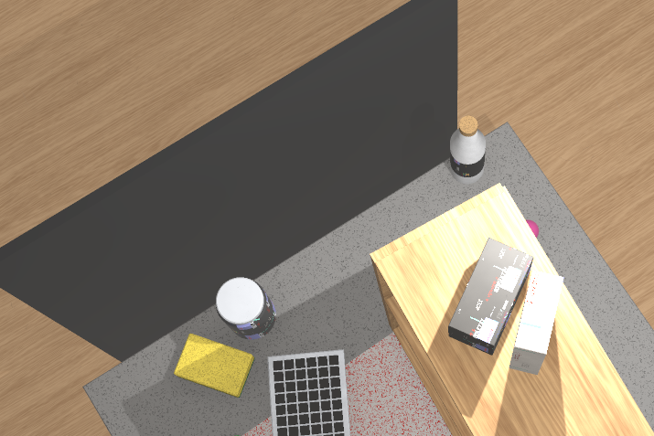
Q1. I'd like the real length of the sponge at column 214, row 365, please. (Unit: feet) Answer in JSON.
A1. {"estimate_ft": 0.4}

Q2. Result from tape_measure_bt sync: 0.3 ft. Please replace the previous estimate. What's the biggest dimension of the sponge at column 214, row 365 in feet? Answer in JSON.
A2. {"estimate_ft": 0.3}

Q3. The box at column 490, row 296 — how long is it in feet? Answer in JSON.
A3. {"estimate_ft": 0.3}

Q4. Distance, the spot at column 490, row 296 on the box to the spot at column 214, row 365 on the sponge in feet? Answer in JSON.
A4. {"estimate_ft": 1.8}

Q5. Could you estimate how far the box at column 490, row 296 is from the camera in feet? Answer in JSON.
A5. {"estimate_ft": 4.1}

